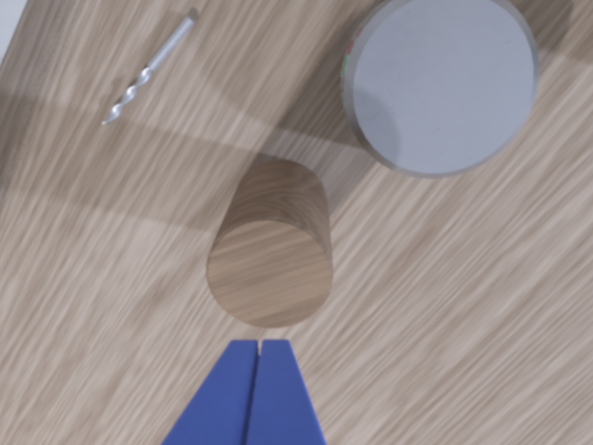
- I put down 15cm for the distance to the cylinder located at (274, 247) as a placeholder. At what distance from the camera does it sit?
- 19.8cm.
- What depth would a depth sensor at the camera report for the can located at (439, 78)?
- 21.6cm.
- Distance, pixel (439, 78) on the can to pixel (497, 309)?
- 15.4cm.
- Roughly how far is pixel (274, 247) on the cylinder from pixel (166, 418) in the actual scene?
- 20.7cm.
